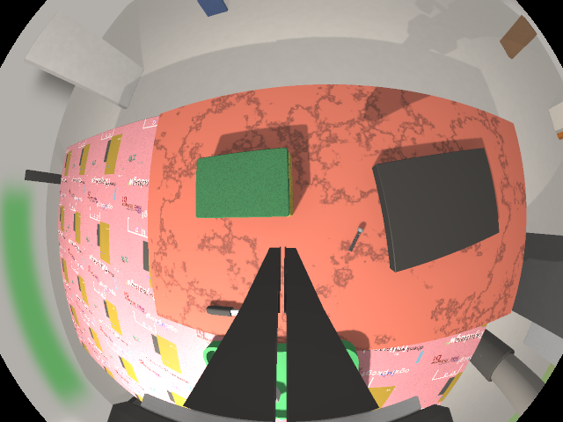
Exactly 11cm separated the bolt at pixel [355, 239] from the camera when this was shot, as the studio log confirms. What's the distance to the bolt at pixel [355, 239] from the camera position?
Using the given value, 11cm.
